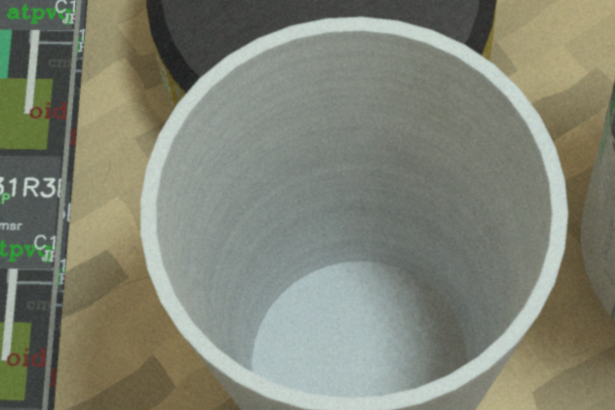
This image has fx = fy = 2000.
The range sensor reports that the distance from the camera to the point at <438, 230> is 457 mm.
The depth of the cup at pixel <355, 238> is 474 mm.
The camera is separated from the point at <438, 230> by 457 mm.
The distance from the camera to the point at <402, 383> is 473 mm.
